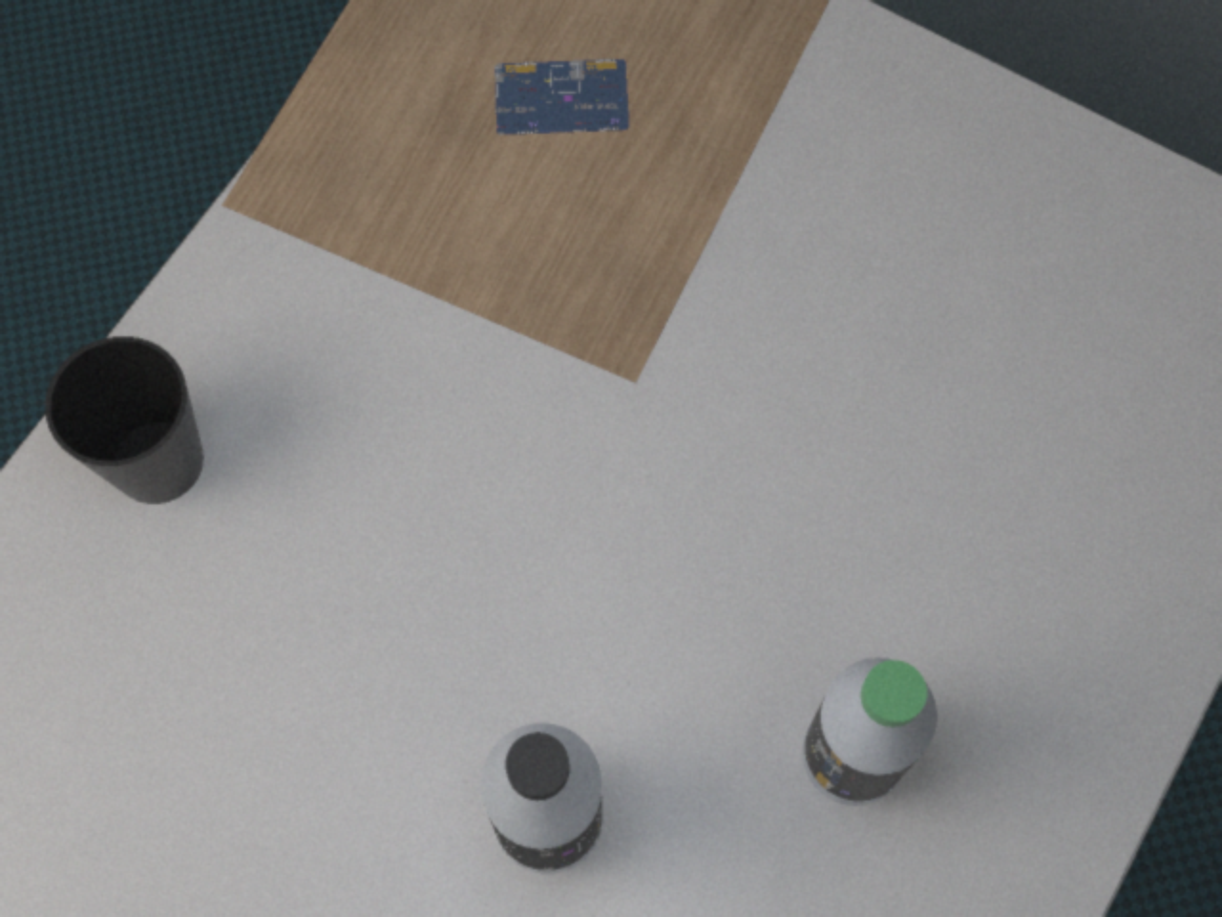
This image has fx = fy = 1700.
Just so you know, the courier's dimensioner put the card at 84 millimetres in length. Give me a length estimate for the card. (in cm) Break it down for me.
Real span = 8.4 cm, as given
So the length is 8.4 cm.
